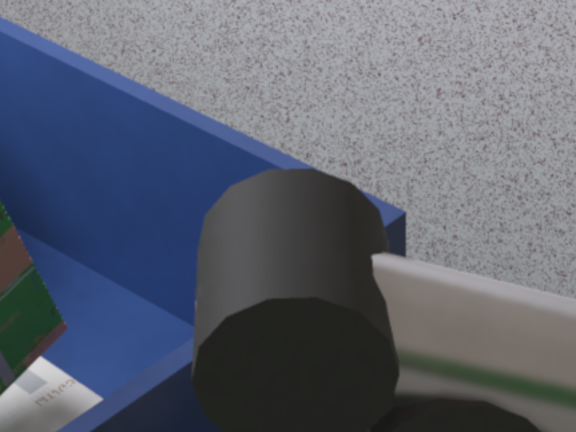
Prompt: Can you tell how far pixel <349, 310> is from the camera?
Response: 0.897 m

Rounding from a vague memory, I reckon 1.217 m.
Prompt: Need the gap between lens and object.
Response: 0.897 m

